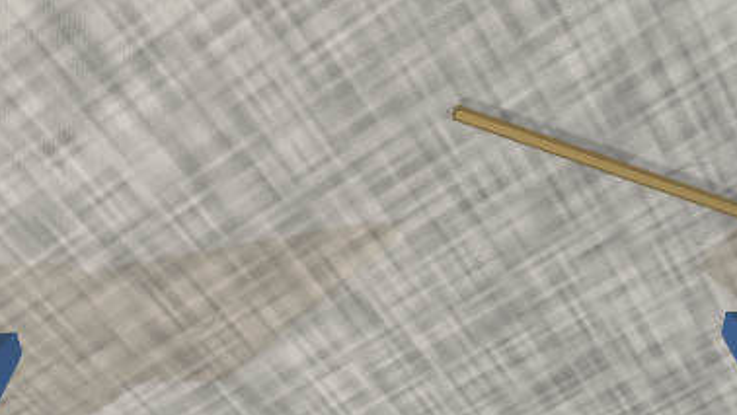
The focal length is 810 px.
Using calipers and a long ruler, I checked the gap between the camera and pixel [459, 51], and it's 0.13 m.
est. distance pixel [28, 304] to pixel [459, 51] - 0.088 m
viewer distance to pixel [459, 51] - 0.13 m
